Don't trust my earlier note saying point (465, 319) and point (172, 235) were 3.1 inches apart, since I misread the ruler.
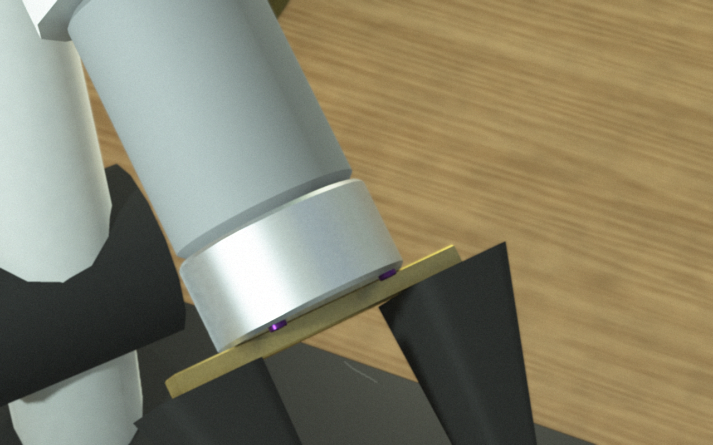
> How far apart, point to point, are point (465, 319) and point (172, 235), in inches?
3.2 inches
